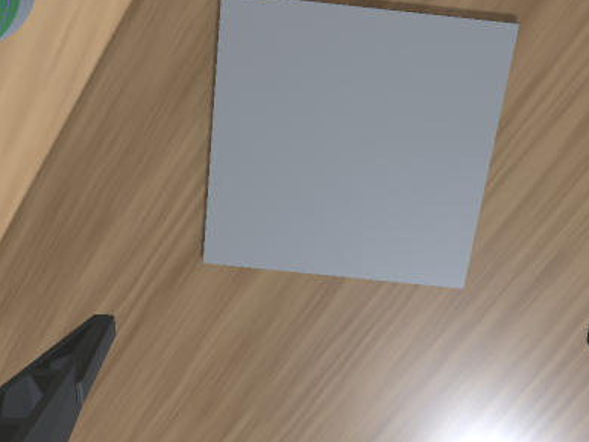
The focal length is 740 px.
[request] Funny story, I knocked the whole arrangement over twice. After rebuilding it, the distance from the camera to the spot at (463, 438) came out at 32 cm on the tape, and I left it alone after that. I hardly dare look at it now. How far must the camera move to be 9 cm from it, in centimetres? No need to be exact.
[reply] 23 cm
